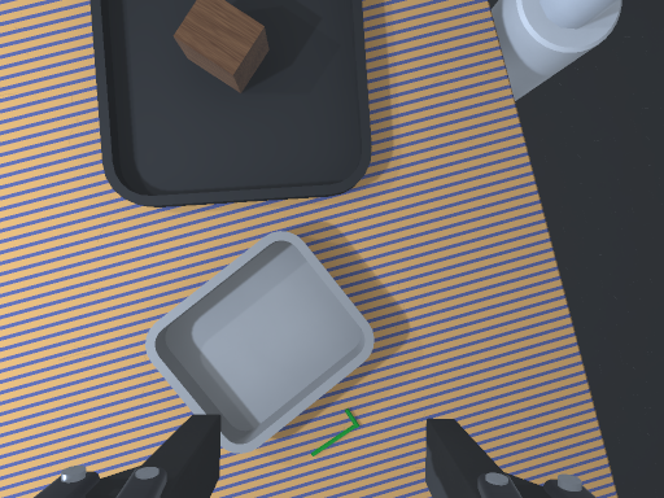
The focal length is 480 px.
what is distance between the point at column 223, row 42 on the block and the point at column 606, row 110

Around 1225 mm.

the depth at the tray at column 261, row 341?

That's 405 mm.

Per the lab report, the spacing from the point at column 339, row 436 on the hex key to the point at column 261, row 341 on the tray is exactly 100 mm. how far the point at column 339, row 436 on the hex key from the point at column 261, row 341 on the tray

The answer is 100 mm.

